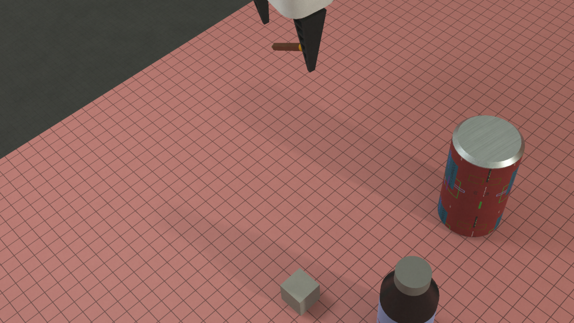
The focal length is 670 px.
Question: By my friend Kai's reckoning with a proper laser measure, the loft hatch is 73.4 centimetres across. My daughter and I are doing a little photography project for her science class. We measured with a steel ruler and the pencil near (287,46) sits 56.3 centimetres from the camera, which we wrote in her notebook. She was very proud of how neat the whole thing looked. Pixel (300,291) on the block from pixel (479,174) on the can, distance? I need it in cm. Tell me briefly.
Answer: Straight line: 17.2 cm.

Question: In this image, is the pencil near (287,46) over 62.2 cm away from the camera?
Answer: no

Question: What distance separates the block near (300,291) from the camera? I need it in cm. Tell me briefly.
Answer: The depth is 54.5 cm.

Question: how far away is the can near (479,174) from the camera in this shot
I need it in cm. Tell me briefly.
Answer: The camera is 52.6 cm from the can near (479,174).

